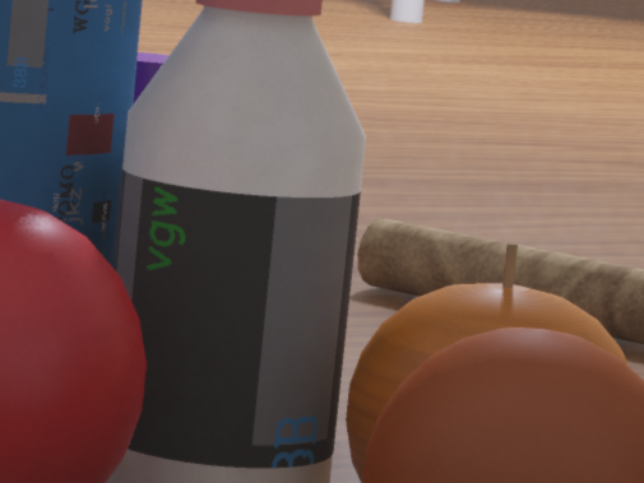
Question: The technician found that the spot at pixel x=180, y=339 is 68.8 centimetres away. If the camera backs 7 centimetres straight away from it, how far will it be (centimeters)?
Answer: It works out to 75.8 centimetres.

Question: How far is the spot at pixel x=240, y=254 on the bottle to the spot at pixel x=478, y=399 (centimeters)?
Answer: It comes to 11 centimetres.

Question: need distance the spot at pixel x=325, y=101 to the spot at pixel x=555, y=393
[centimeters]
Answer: It comes to 12.9 centimetres.

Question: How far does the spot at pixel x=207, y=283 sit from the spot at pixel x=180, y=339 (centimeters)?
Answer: I get 1.5 centimetres.

